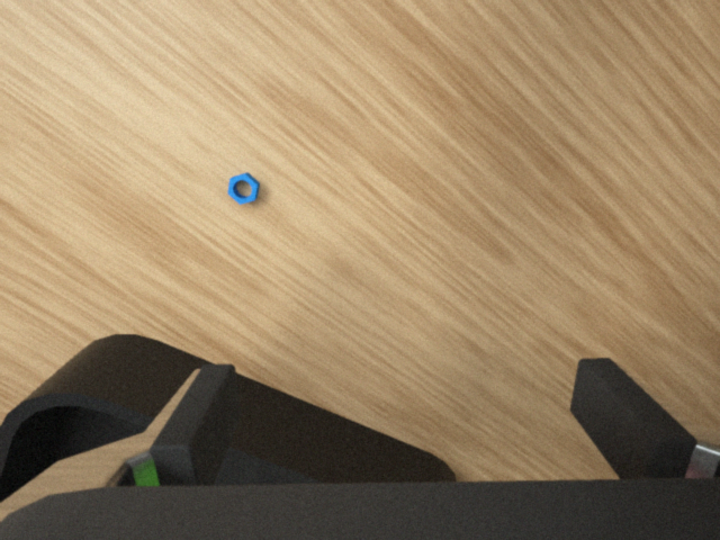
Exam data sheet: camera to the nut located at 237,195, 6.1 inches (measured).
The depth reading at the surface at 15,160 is 6 inches.
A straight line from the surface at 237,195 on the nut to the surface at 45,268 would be 3.4 inches long.
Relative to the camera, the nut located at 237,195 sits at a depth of 6.1 inches.
